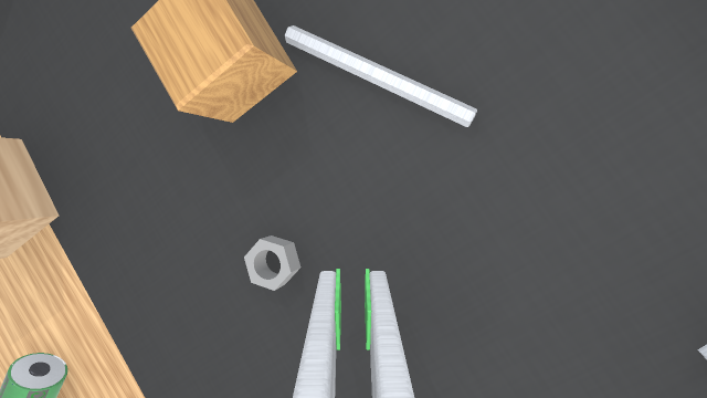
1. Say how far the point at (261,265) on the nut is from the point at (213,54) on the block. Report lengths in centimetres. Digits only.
7.2
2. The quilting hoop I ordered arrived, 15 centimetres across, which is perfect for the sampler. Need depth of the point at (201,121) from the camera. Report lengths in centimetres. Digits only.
15.2
